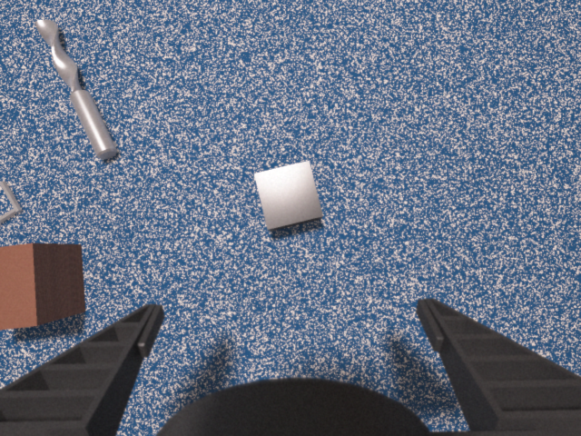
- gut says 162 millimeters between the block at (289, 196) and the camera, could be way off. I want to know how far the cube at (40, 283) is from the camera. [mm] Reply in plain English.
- Somewhere near 195 millimeters.
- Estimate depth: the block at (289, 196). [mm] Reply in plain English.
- Roughly 215 millimeters from the viewpoint.
